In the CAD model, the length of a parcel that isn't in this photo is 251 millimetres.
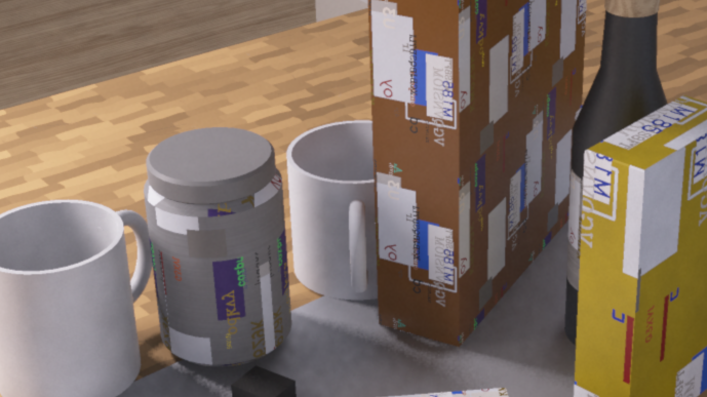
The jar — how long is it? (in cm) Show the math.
Depth ≈ 84.1 cm
Edge pixels: (206, 129), (234, 365)
Apparent size = √((234 − 206)² + (365 − 129)²) = 238 px
Focal length ≈ 1400 px
Real size = depth × apparent size ÷ focal length = 84.1 × 238 ÷ 1400 = 14.3 cm
